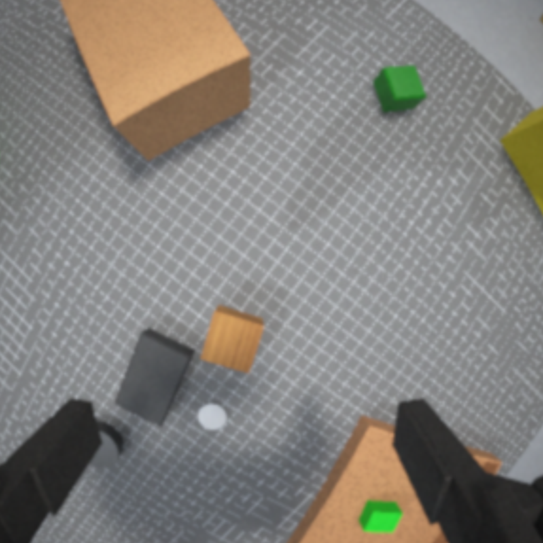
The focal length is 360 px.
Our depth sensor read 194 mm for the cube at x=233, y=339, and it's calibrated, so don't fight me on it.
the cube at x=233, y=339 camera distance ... 194 mm
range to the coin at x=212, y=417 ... 221 mm
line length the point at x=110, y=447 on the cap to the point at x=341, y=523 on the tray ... 178 mm
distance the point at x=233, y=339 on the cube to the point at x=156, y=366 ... 52 mm
